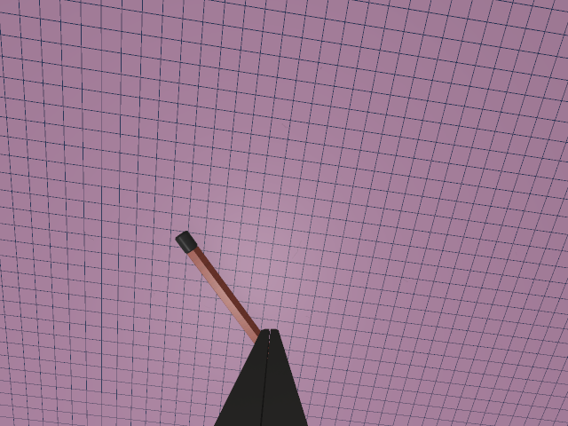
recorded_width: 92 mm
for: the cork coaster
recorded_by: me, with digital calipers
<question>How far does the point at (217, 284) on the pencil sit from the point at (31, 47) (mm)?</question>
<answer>179</answer>
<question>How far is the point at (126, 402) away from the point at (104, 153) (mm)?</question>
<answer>191</answer>
